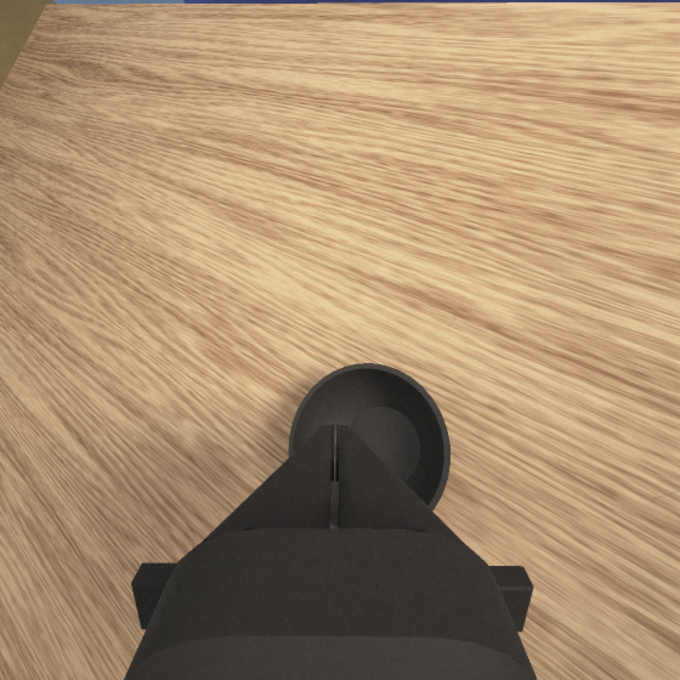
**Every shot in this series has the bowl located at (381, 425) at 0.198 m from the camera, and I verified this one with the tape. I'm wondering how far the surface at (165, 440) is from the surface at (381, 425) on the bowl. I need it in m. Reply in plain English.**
Straight line: 0.154 m.

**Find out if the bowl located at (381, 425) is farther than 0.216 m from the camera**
no

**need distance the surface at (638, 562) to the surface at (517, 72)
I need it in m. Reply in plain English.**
0.244 m

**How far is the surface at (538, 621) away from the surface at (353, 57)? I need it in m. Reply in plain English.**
0.337 m

